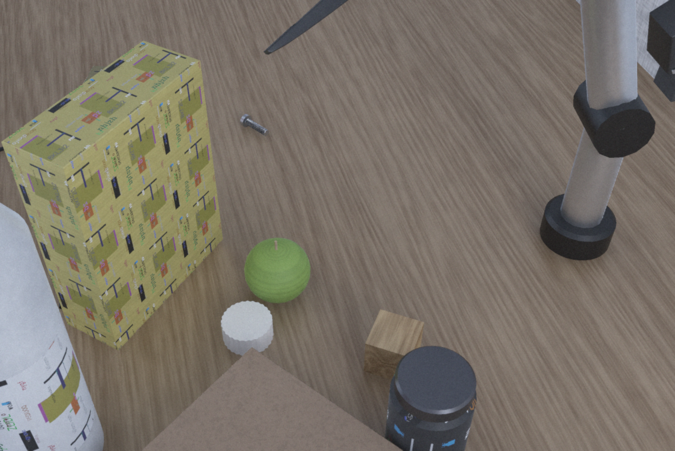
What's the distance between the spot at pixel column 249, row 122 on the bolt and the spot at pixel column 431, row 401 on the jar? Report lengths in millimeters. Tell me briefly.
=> Just about 480 mm.
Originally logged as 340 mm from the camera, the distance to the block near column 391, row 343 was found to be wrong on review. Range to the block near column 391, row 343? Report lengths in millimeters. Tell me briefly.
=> 671 mm from the camera.
